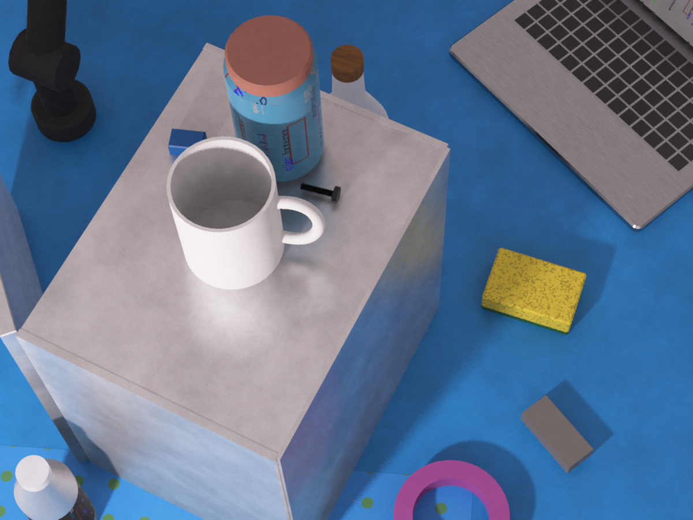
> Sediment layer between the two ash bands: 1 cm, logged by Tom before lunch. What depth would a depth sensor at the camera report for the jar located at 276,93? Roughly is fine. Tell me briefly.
Measured from the camera, the jar located at 276,93 is 110 cm away.
